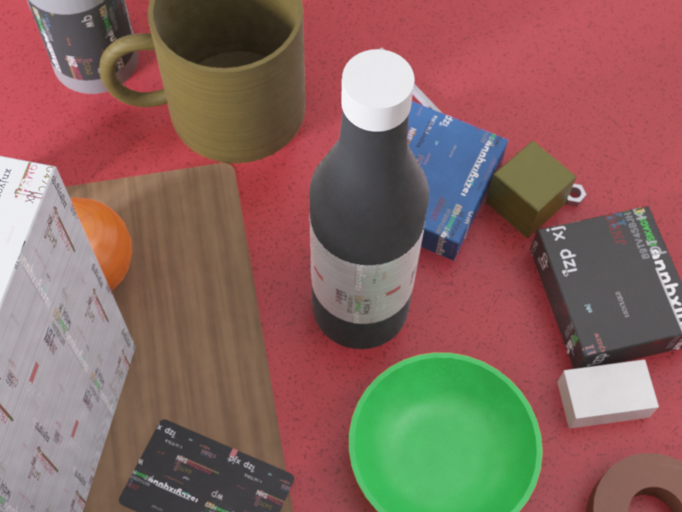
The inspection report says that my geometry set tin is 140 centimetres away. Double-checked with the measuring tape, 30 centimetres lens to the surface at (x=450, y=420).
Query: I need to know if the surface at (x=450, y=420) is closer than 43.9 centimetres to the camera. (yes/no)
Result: yes
